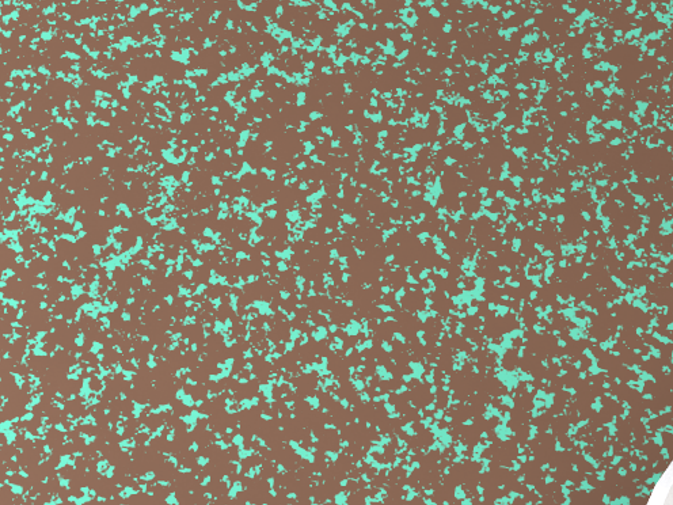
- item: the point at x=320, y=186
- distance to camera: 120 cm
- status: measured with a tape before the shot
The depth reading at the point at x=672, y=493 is 109 cm.
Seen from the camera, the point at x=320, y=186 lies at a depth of 120 cm.
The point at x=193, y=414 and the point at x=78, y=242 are 9 cm apart.
